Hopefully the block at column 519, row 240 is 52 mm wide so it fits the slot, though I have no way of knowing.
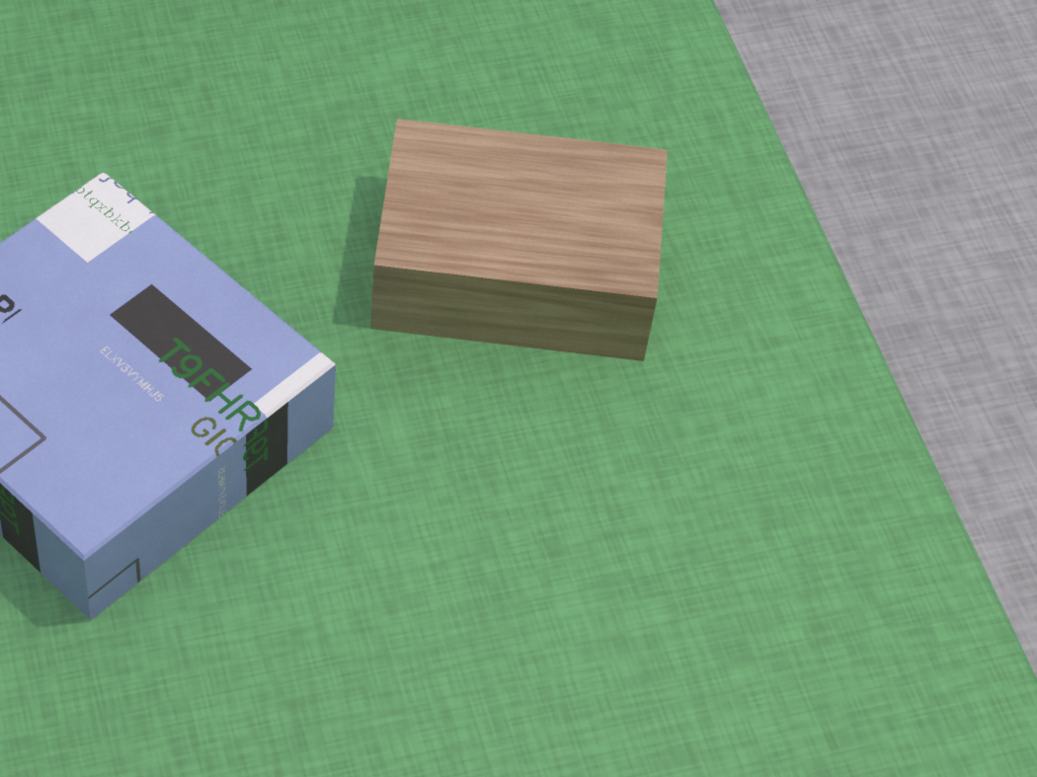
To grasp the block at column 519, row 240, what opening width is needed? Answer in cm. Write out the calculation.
Depth ≈ 62.2 cm
Edge pixels: (380, 223), (658, 255)
Span in the image = sqrt((658 - 380)^2 + (255 - 223)^2) = 280 px
Focal length ≈ 2420 px
Actual span = depth * span in the image / focal length = 62.2 * 280 / 2420 = 7.2 cm
